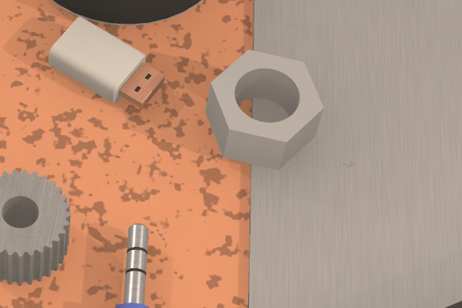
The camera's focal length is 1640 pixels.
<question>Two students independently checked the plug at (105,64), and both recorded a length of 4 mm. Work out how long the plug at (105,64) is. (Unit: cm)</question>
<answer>I think there's been a mix-up: it looks like 4 cm, not 4 mm.</answer>
